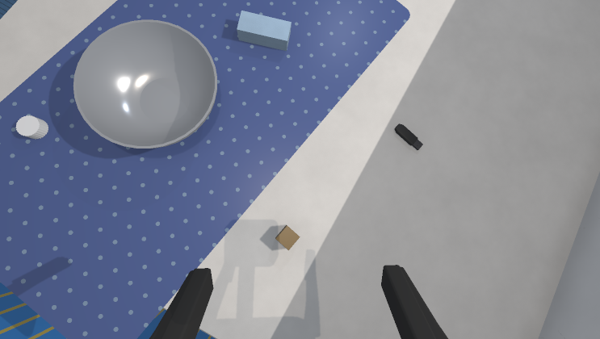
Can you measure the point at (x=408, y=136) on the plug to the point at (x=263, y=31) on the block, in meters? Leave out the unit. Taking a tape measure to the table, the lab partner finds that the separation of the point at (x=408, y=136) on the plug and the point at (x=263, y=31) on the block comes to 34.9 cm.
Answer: 0.349
